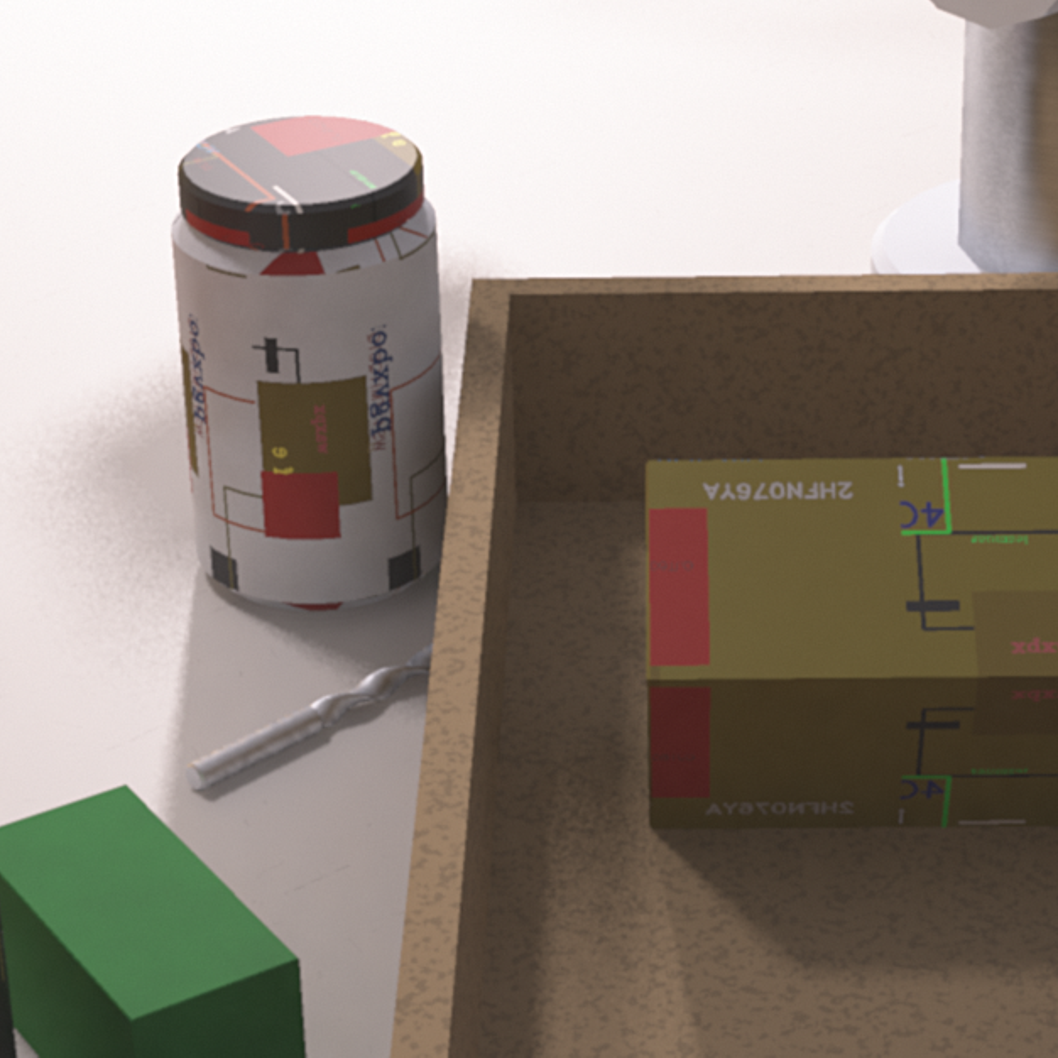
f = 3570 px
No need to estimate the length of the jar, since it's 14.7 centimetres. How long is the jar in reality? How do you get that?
Actual size ≈ 14.7 cm (your figure)
No estimate is needed, so the answer is 14.7 cm.
